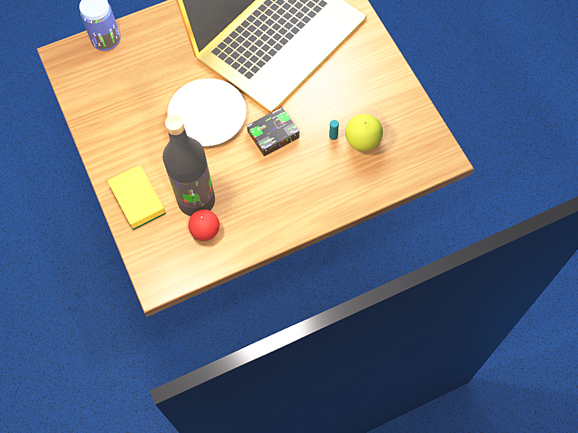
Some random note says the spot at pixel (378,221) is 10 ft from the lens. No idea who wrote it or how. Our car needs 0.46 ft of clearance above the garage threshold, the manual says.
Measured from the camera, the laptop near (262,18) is 6 ft away.
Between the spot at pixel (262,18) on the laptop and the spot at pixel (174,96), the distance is 1 ft.
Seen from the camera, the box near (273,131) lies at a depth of 5 ft.
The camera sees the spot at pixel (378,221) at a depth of 8 ft.
